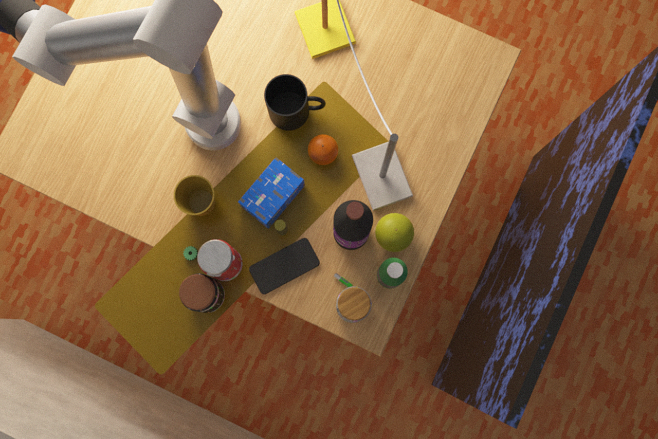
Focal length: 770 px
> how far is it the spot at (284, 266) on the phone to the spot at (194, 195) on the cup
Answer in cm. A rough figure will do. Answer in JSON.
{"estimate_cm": 25}
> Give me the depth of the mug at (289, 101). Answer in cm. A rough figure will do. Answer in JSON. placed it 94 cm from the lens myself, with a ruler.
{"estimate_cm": 94}
